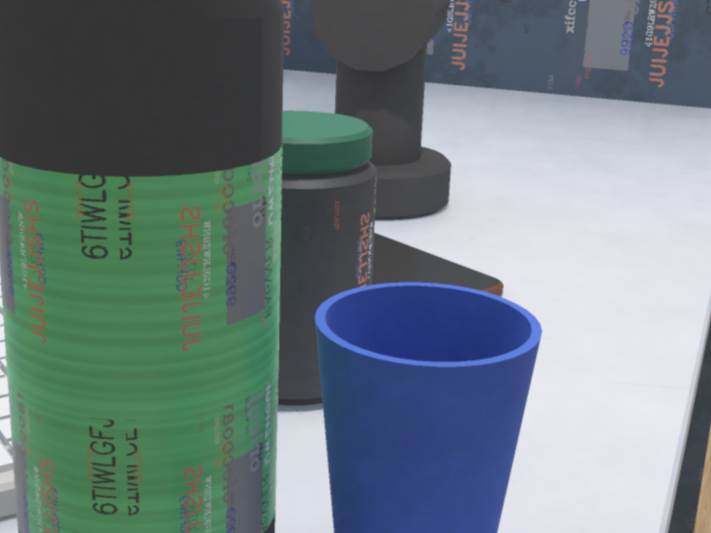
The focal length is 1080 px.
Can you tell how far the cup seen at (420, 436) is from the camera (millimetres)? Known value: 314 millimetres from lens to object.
314 millimetres
